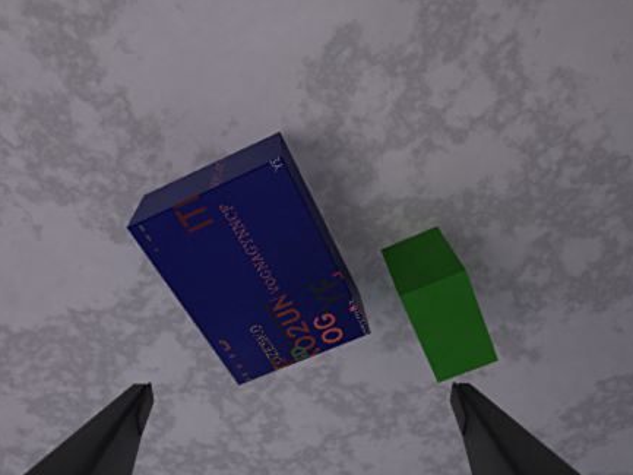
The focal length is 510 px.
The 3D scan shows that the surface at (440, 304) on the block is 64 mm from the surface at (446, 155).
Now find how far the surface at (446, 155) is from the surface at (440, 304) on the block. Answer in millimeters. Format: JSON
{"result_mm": 64}
